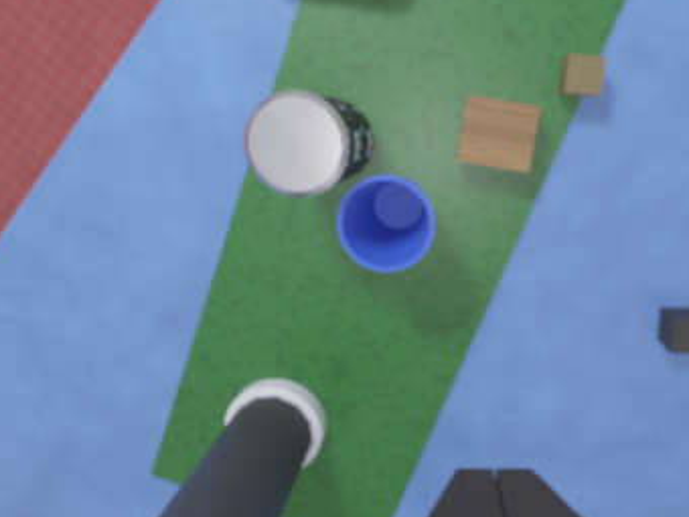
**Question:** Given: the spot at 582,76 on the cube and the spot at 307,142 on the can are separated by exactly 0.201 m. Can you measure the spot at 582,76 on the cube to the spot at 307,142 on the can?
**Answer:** 0.201 m

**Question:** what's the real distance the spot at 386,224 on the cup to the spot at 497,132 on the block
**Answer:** approx. 0.114 m

